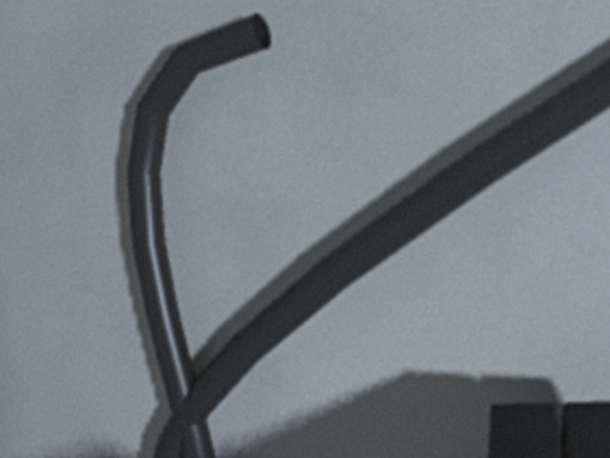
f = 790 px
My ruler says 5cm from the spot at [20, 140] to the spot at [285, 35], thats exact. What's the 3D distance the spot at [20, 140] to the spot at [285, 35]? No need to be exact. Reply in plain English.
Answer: It's 5cm, as stated.
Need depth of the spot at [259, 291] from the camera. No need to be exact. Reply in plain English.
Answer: 11cm.
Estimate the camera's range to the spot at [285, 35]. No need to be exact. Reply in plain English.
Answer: The camera is 10cm from the spot at [285, 35].
